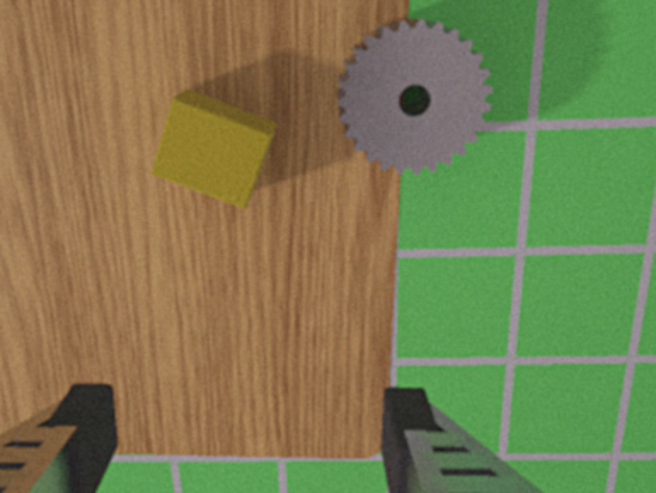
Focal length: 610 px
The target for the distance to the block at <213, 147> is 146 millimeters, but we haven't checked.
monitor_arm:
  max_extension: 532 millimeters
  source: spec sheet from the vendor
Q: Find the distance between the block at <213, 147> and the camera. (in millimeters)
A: 191 millimeters
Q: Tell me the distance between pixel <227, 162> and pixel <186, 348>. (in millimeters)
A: 88 millimeters
